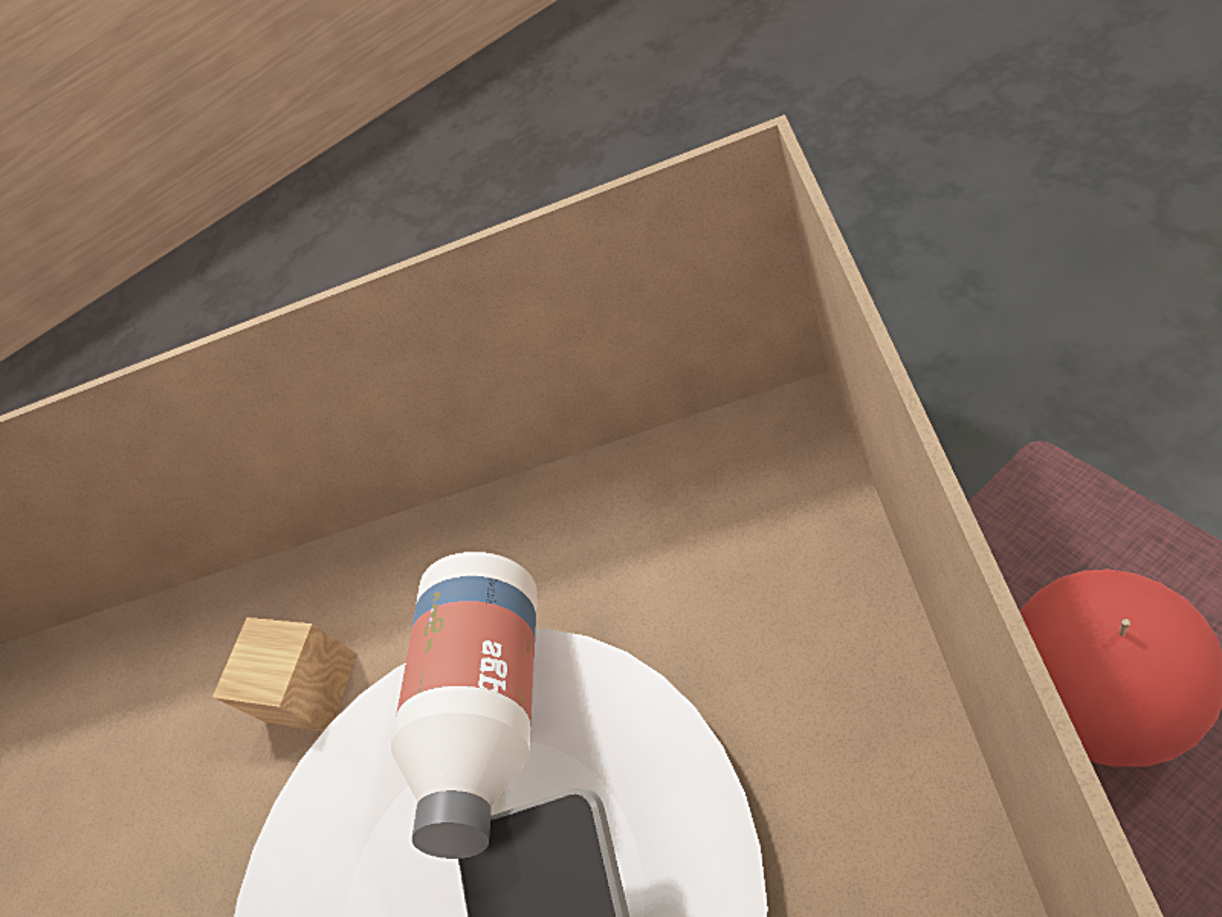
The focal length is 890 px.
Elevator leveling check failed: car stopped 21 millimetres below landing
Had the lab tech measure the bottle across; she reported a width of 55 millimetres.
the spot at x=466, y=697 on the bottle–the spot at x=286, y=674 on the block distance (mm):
136
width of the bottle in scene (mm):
55
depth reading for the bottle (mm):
363
